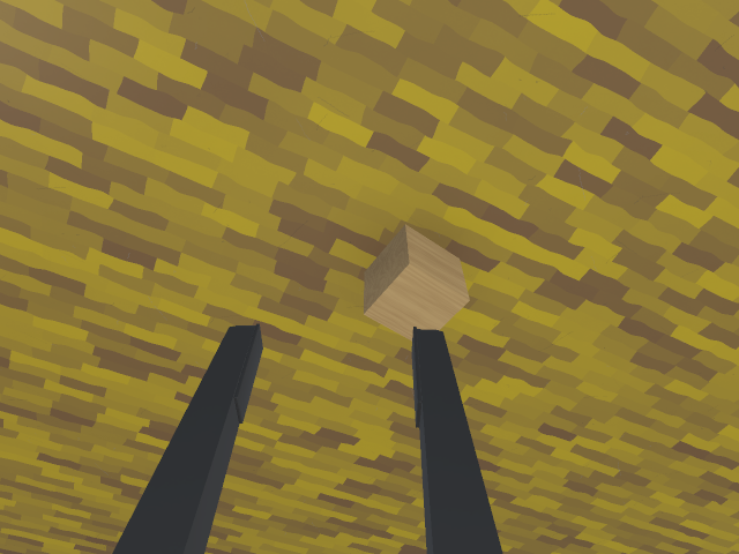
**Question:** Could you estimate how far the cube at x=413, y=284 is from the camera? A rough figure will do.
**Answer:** 10 inches

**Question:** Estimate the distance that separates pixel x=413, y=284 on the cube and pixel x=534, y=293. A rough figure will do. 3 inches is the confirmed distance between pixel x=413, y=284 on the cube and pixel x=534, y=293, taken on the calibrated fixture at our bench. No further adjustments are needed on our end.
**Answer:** 3 inches

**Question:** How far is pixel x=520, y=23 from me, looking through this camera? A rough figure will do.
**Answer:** 8 inches

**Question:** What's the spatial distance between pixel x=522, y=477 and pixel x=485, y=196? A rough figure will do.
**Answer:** 8 inches

